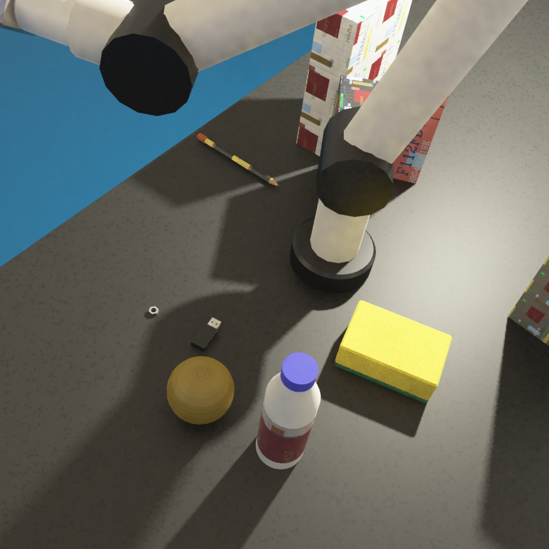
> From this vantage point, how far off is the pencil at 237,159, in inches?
That's 35.2 in.
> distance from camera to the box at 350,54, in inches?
31 in or so.
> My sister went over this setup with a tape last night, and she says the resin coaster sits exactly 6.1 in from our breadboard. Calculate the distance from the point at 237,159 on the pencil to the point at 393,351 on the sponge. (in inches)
Looks like 14.4 in.
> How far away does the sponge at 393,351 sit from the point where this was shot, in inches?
It's 26.9 in away.
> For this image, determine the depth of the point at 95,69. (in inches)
Its depth is about 82.8 in.
